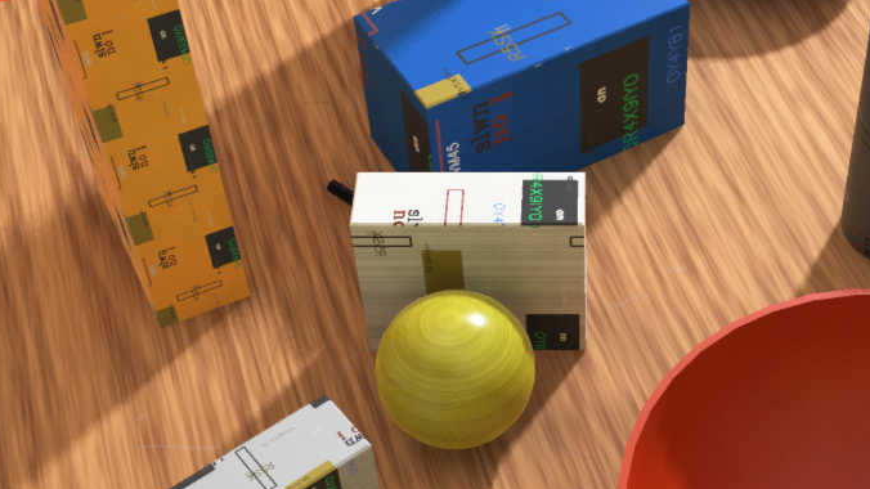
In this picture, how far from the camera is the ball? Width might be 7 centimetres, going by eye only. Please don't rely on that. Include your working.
Physical size ≈ 5.8 cm
Opposite edges: (398, 425), (511, 312)
Size in pixels = √((511 − 398)² + (425 − 312)²) = 160 px
Focal length ≈ 1640 px
Depth = focal length × physical size / size in pixels = 1640 × 5.8 / 160 = 59.5 cm
